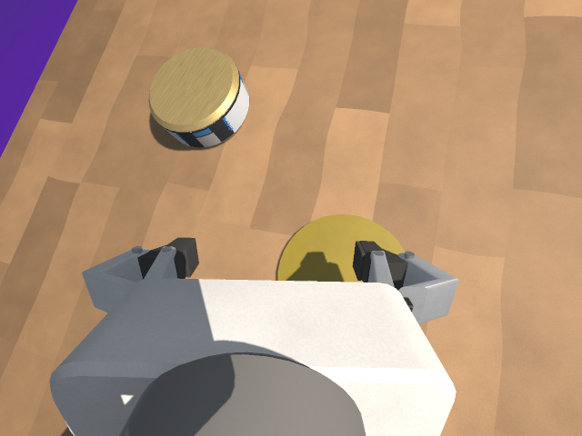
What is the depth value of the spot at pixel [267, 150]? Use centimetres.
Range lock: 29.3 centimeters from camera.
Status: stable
29.3 centimeters
